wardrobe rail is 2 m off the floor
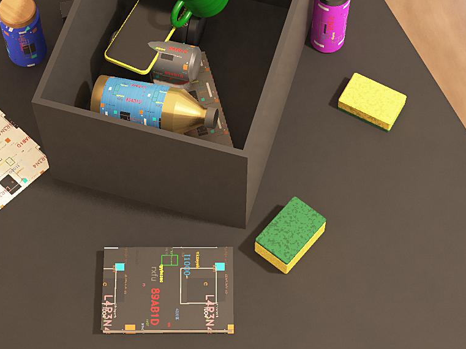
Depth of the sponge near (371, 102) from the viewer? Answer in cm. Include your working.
Real span: about 6.1 cm
Opposite edges: (363, 120), (379, 84)
Span in the image = sqrt((379 - 363)^2 + (120 - 84)^2) = 39 px
Focal length: about 1240 px
Distance from the camera = focal length * real span / span in the image = 1240 * 6.1 / 39 = 193.9 cm
